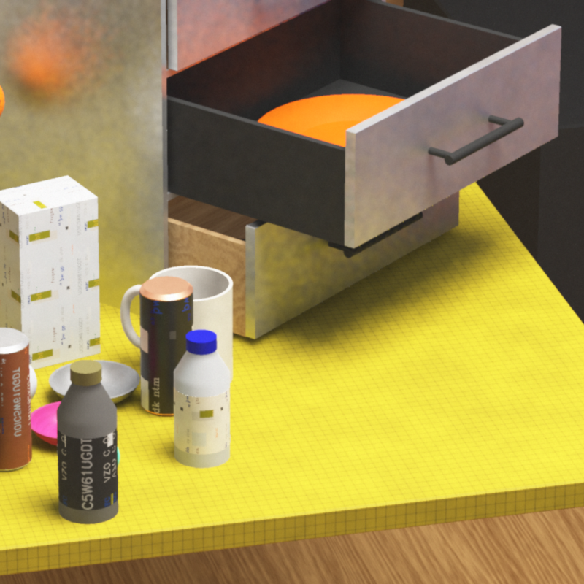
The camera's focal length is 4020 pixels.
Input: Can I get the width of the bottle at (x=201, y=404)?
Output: roughly 5 cm
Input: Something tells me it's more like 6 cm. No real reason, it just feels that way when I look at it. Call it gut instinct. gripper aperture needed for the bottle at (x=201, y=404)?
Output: roughly 5 cm
